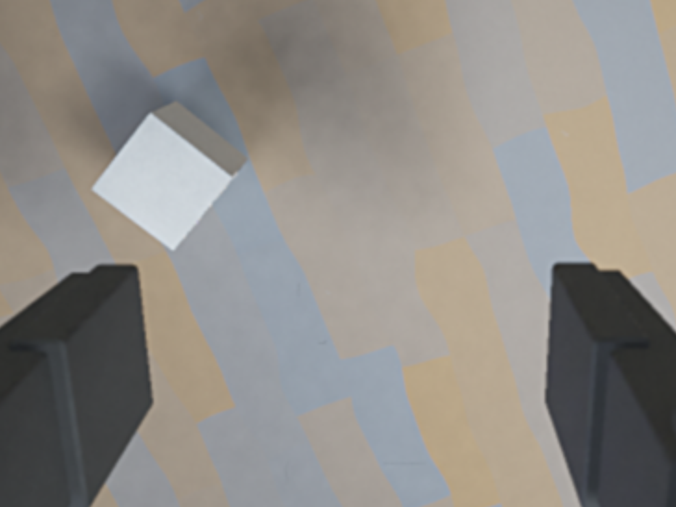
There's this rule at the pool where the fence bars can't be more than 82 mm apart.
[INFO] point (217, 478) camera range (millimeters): 212
